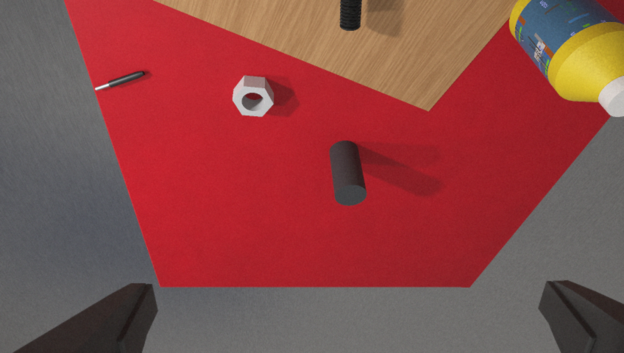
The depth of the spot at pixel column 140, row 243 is 77.2 inches.
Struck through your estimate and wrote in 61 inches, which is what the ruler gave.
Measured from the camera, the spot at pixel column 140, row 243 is 61 inches away.
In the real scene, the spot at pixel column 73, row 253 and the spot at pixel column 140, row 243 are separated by 10.8 inches, point to point.
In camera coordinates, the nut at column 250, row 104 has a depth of 14.2 inches.
